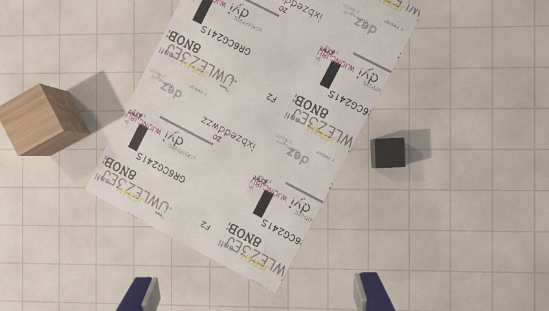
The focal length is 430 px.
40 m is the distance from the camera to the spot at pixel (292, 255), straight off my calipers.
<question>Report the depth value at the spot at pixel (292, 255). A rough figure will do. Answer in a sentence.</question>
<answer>I think there's been a mix-up: it looks like 40 cm, not 40 m.</answer>
